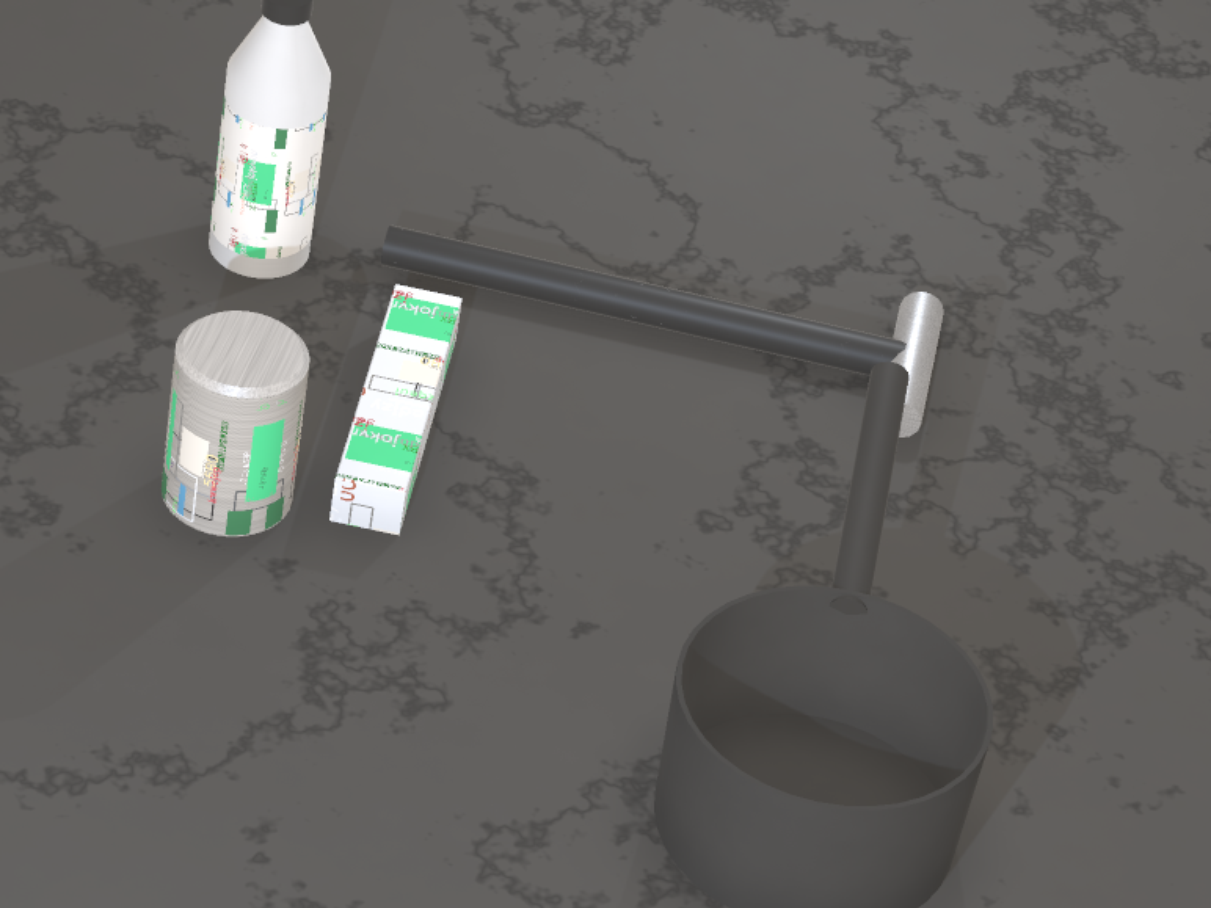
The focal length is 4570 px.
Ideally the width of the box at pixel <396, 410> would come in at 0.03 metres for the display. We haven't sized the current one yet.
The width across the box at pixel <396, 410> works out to 0.04 metres.
